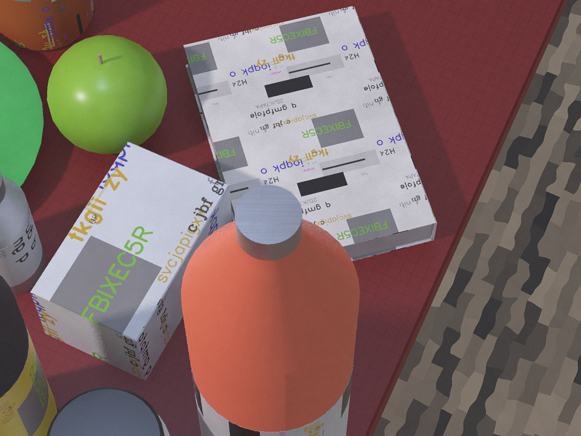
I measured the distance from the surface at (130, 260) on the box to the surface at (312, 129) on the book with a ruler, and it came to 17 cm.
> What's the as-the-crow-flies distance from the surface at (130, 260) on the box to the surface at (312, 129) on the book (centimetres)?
17 cm
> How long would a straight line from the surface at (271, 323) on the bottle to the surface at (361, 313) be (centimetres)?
approximately 29 cm
